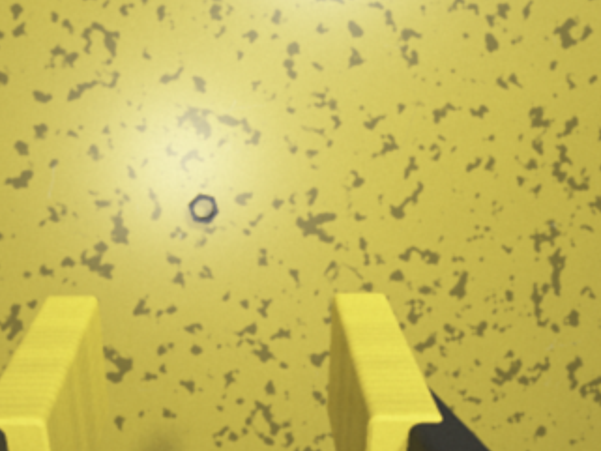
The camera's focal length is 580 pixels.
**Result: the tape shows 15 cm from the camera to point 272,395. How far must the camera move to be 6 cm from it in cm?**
9 cm

